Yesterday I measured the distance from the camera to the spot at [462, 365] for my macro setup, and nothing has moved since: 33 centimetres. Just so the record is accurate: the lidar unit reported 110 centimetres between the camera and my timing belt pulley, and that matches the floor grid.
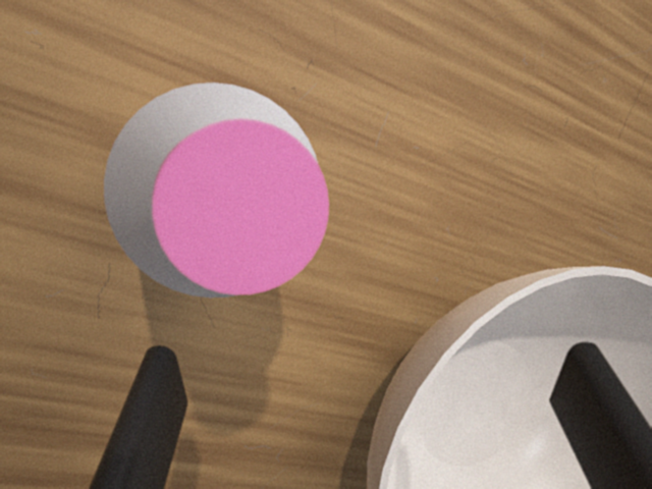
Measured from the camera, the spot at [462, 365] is 33 centimetres away.
